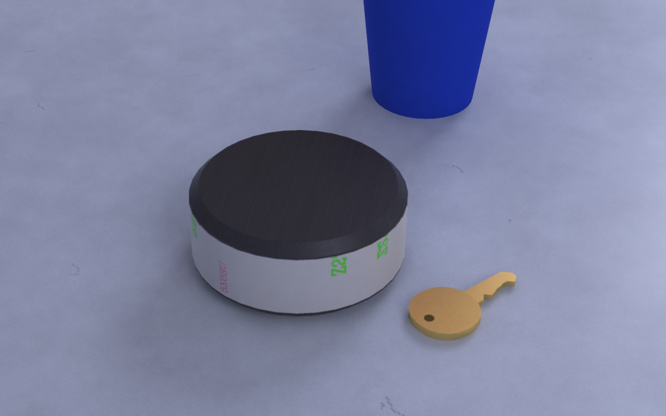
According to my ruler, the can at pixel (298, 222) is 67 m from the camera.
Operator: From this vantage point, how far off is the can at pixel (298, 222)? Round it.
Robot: That 67 m doesn't fit this picture. I'd estimate 0.44 m.
